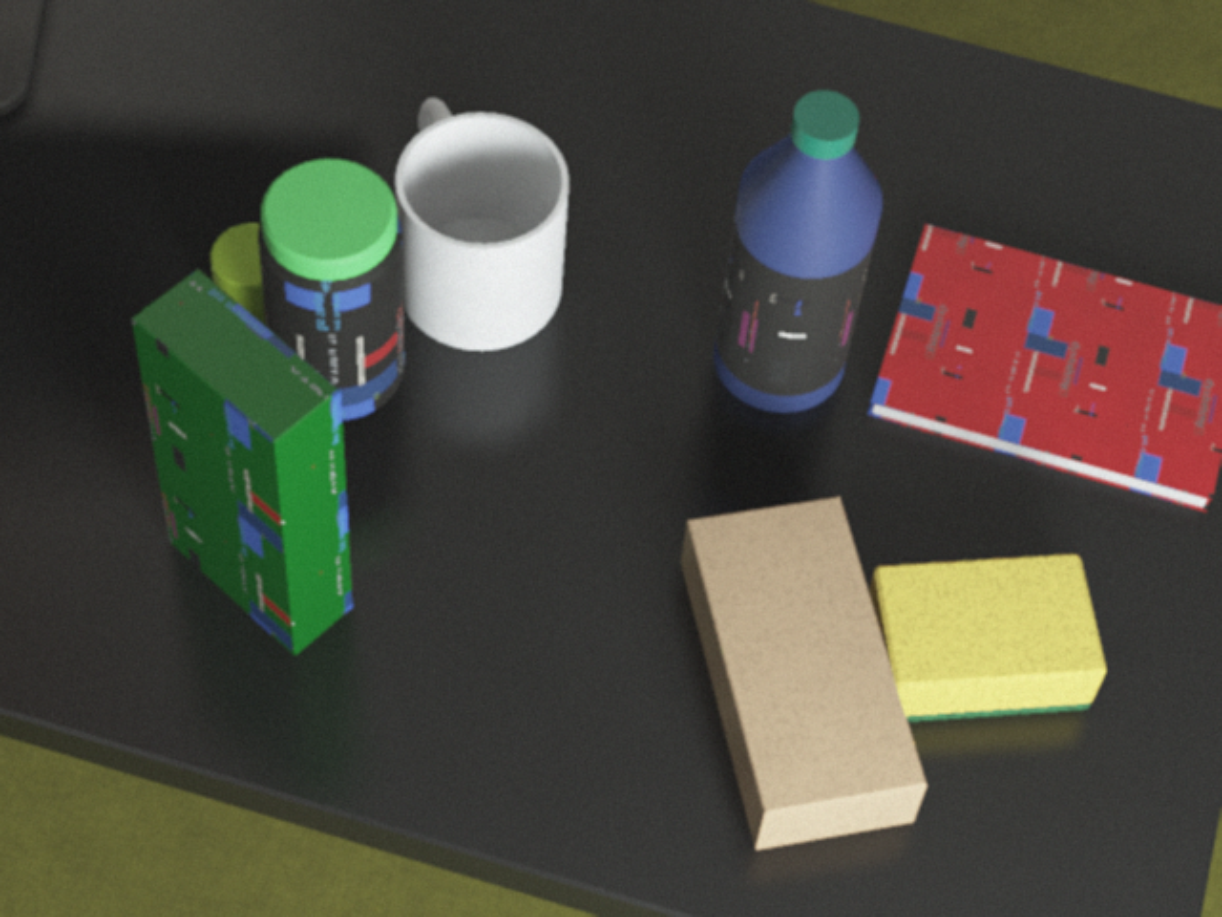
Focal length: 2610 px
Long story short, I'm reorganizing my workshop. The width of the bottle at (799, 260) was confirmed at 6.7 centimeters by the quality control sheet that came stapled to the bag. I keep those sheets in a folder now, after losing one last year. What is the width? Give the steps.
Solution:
Actual span = 6.7 cm (your figure)
There's nothing to calculate: the width is 6.7 cm.
